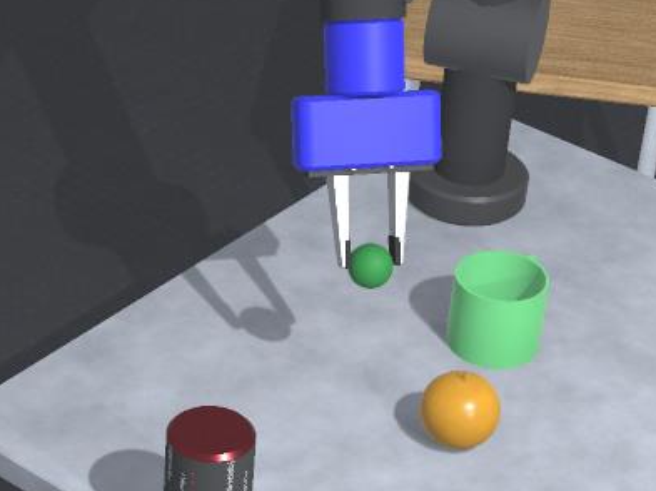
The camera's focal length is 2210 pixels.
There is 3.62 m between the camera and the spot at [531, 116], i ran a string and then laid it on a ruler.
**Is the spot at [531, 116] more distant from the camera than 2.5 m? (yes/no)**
Yes.

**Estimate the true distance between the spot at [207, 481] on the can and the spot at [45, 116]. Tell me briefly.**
1.91 m

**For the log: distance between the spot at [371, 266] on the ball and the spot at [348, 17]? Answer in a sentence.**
I get 0.2 m.

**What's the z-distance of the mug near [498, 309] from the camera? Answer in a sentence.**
The depth is 1.93 m.

